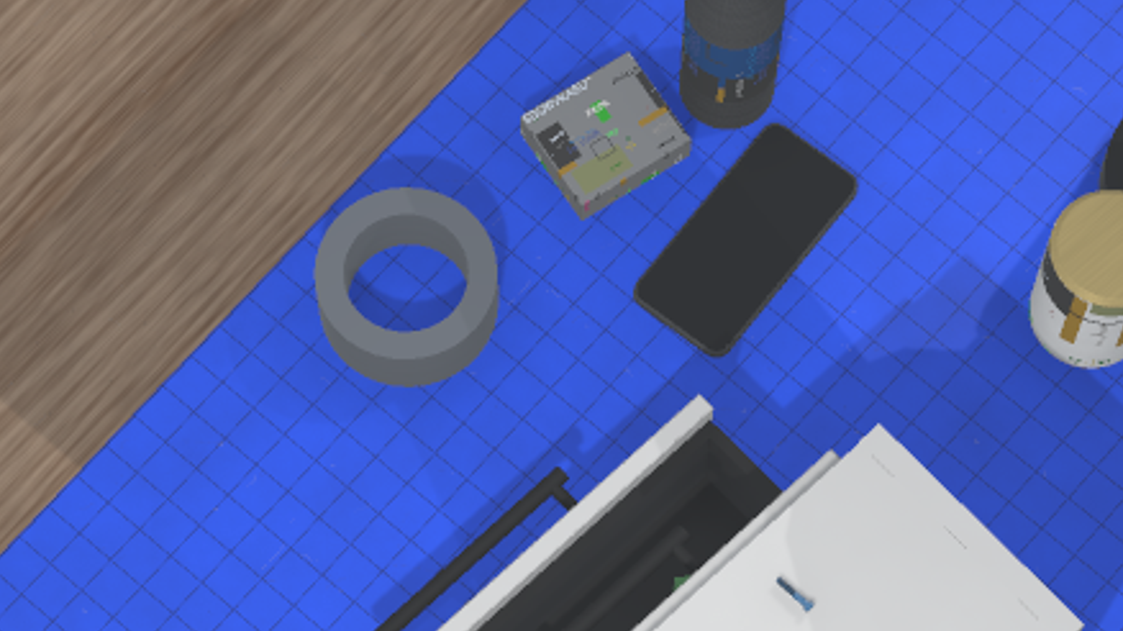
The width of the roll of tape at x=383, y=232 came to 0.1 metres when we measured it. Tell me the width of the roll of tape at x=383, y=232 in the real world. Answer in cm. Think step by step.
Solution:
Real span ≈ 10.0 cm (as stated)
No estimate is needed, so the answer is 10.0 cm.
